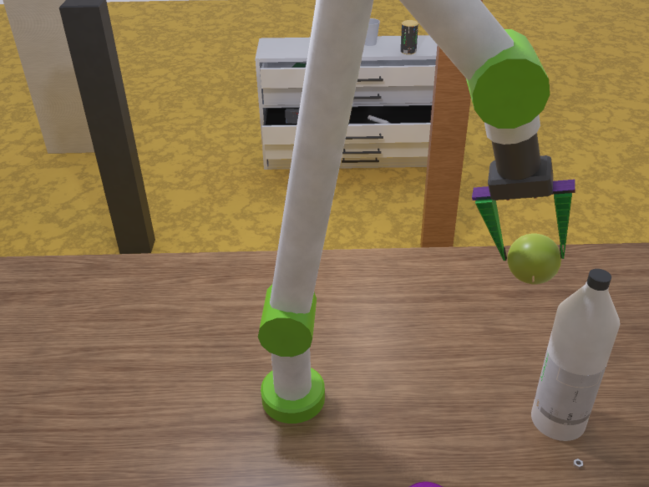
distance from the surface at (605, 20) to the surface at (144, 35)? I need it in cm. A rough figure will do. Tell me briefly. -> Just about 309 cm.
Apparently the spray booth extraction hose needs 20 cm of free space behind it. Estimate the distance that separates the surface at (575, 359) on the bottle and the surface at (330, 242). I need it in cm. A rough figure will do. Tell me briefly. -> About 166 cm apart.
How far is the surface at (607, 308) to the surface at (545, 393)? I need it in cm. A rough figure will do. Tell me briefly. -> approx 19 cm
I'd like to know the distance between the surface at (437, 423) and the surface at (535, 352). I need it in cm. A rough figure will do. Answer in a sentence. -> It's about 26 cm.
